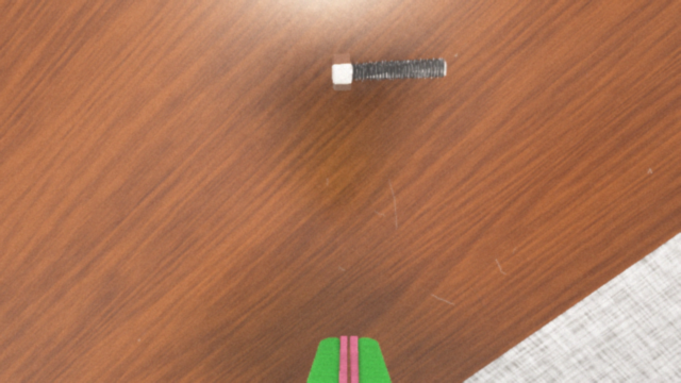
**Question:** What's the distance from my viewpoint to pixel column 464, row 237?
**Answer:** I'd estimate 17 centimeters.

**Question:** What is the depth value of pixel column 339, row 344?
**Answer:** The camera is 12 centimeters from pixel column 339, row 344.

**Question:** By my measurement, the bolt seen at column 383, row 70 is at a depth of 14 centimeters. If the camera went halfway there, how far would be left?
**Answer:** Going by the figure you gave, it's 7 centimeters.

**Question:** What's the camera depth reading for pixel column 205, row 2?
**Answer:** 14 centimeters from the camera.

